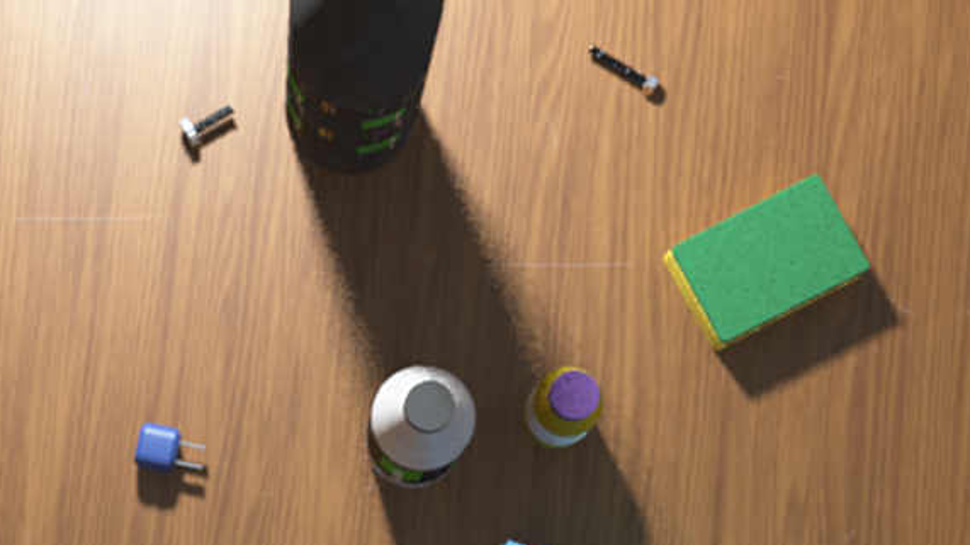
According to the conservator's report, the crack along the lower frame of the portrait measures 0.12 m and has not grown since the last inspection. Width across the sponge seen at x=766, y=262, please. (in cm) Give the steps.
Distance ≈ 147.5 cm
Opposite edges: (741, 213), (791, 311)
Span in the image = √((791 - 741)² + (311 - 213)²) = 110 px
Focal length ≈ 2290 px
True span = distance × span in the image / focal length = 147.5 × 110 / 2290 = 7.1 cm
